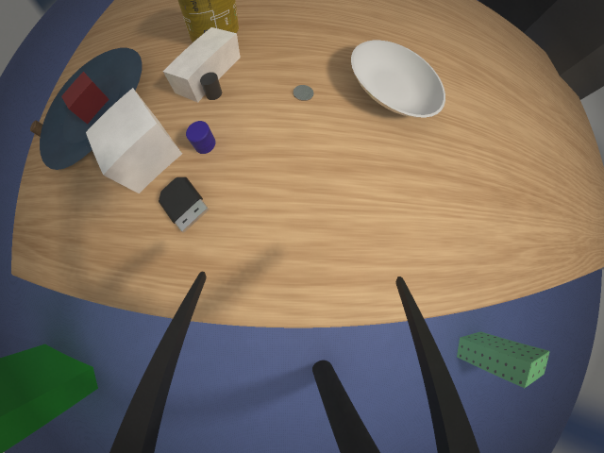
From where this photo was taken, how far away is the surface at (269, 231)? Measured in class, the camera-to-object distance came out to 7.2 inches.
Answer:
7.2 inches
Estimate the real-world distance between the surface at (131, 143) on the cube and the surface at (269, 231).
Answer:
4.8 inches
